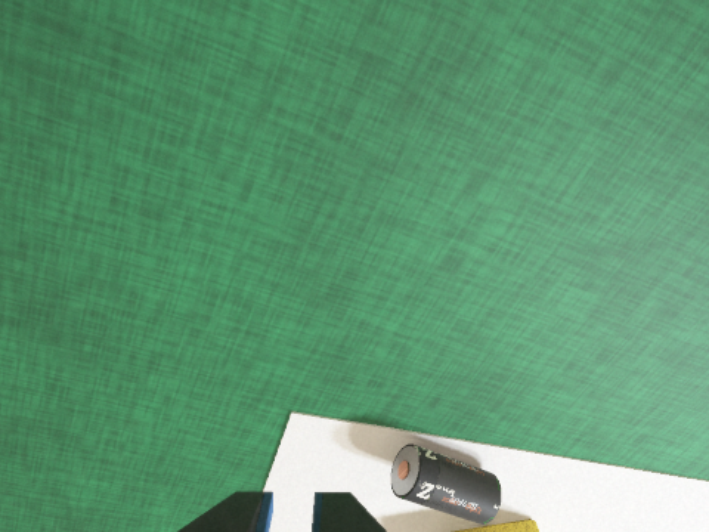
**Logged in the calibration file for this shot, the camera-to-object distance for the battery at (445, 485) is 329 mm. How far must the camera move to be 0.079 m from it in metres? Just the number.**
0.25

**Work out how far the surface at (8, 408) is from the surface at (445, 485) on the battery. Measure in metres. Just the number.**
0.258

